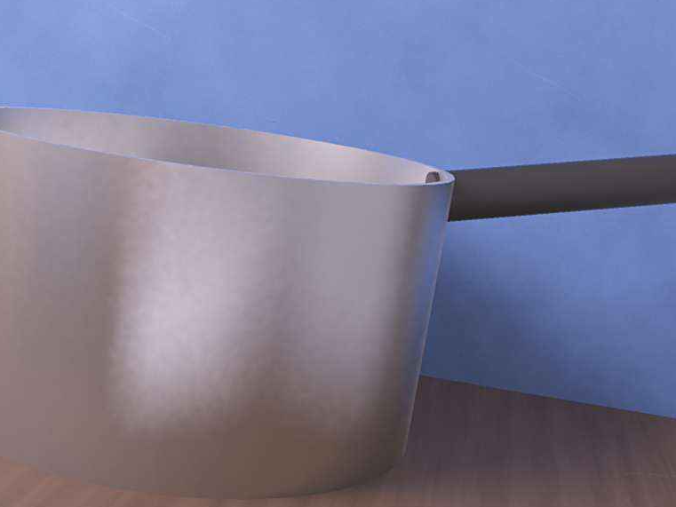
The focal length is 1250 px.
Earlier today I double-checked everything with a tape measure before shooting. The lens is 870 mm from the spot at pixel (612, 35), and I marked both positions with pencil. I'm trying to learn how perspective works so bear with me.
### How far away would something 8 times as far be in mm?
6960

